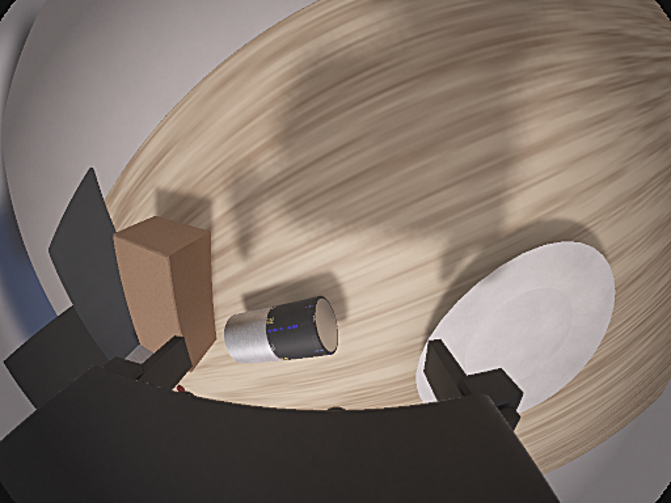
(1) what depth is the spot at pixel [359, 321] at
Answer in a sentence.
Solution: The spot at pixel [359, 321] sits about 14.9 cm away.
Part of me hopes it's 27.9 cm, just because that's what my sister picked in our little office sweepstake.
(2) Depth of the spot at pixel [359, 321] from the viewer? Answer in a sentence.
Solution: It's 14.9 cm away.
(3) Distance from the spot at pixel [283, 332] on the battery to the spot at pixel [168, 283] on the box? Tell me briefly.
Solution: Straight line: 6.6 cm.
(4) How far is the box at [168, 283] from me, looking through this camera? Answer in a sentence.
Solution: It's about 11.1 cm away.
